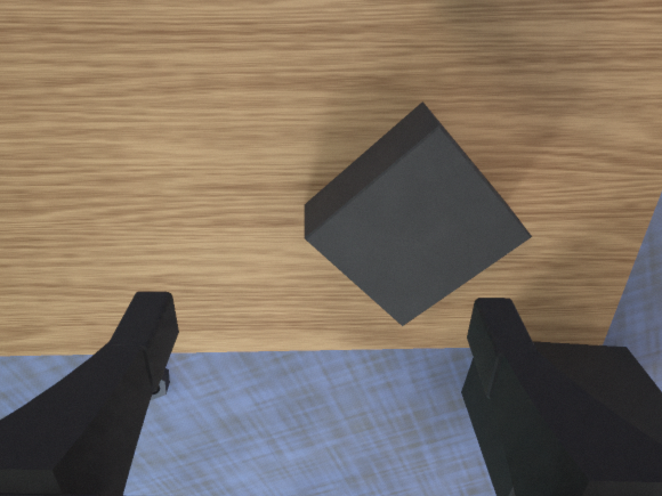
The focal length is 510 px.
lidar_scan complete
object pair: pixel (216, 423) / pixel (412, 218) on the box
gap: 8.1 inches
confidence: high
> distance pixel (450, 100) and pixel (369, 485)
about 11.2 inches
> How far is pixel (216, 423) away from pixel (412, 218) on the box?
8.1 inches
